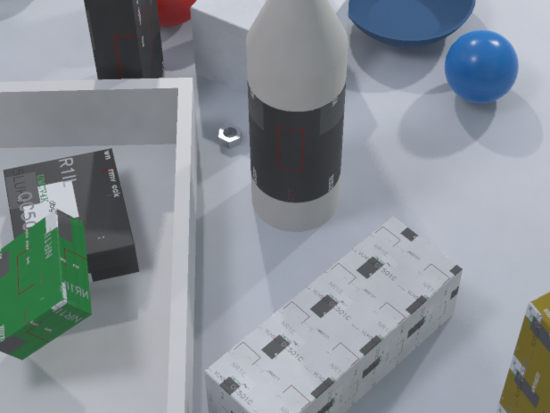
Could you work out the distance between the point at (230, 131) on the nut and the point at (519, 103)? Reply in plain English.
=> Roughly 26.9 cm in a straight line.
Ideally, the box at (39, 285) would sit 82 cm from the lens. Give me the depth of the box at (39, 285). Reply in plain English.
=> 84.8 cm from the camera.
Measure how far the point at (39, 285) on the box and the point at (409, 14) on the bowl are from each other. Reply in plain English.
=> Roughly 49.6 cm.
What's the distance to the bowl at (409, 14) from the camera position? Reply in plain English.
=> Maybe 115.5 cm.
